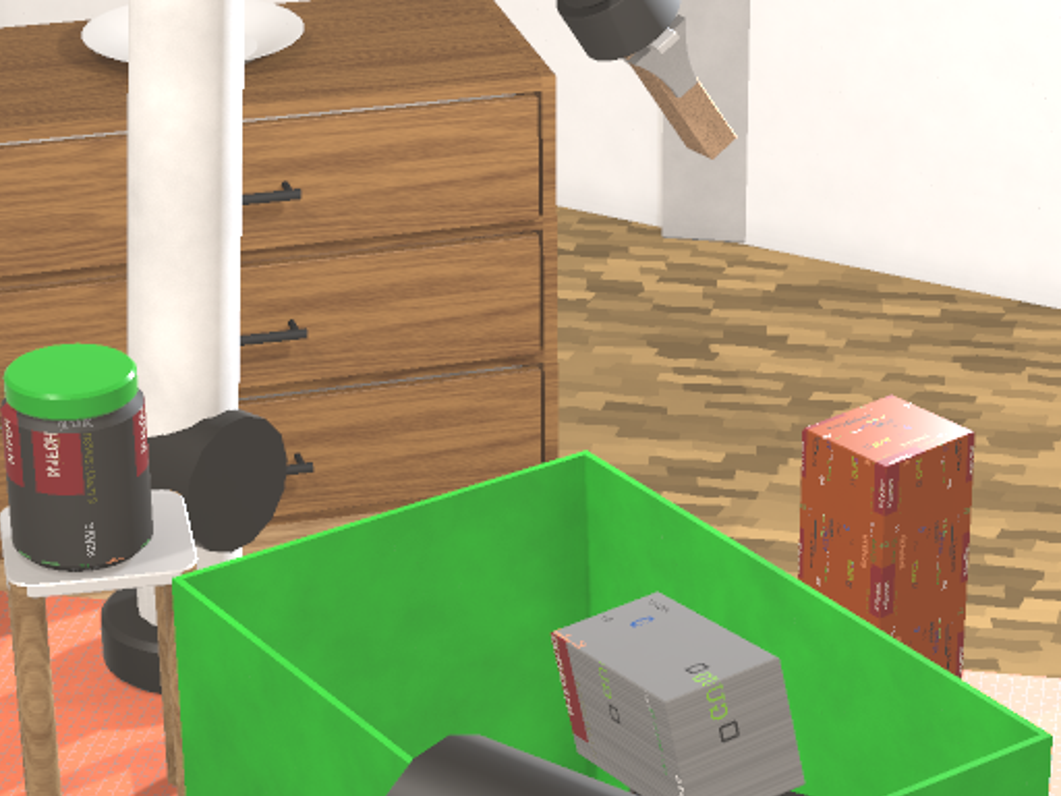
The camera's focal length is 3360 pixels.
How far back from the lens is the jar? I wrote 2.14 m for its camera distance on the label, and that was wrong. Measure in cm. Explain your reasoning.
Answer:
Real size ~ 7.4 cm
Endpoints: (5, 463), (145, 452)
Apparent size = sqrt((145 - 5)**2 + (463 - 452)**2) = 140 px
Distance from the camera = focal length * real size / apparent size = 3360 * 7.4 / 140 = 177.6 cm
